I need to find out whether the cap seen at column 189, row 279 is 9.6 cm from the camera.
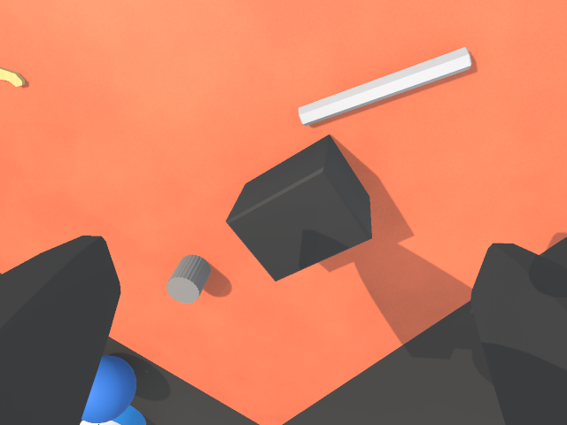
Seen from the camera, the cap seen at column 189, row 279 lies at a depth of 20.2 cm.
